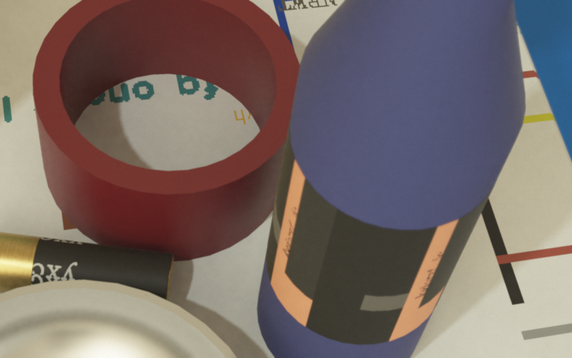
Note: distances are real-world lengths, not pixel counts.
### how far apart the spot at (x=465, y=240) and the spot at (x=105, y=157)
0.126 meters

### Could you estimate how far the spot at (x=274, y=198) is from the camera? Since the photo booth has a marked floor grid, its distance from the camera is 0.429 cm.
That 0.429 cm doesn't fit this picture. I'd estimate 0.429 meters.

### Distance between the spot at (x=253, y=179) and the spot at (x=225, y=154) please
0.056 meters

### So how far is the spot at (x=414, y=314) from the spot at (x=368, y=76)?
0.11 meters

